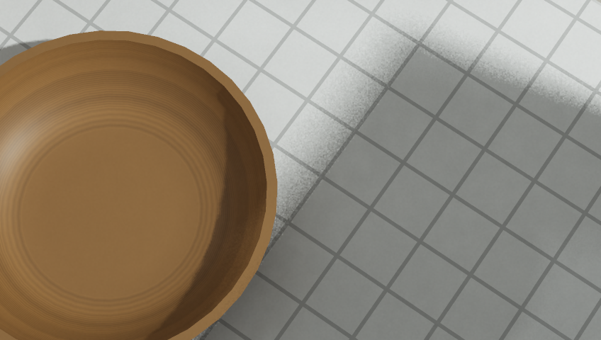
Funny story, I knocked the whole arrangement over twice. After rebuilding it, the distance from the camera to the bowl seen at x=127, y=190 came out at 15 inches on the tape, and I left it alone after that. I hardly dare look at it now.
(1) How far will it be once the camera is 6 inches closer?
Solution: It works out to 9 inches.
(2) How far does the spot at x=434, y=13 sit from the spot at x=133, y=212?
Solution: It comes to 4.3 inches.
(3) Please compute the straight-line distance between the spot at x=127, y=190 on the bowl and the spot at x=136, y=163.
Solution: 0.3 inches
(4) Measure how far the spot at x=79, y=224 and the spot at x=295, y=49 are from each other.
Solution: I get 3.2 inches.
